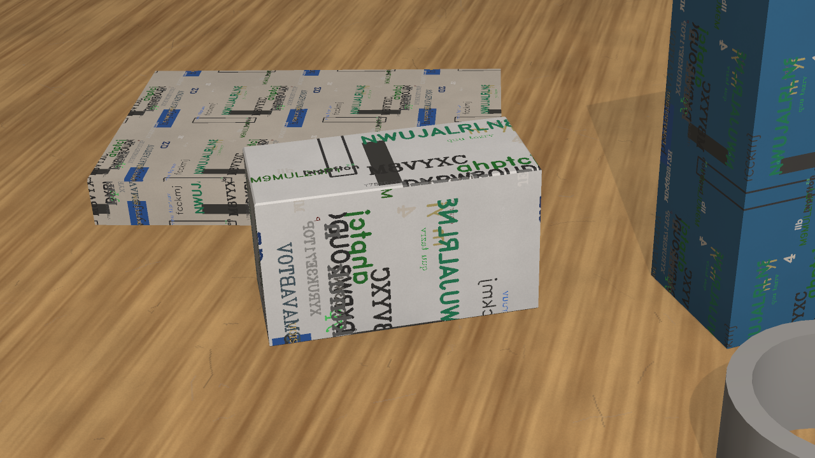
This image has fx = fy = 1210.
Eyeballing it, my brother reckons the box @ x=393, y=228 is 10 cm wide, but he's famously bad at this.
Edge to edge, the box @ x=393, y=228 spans 13.2 cm.
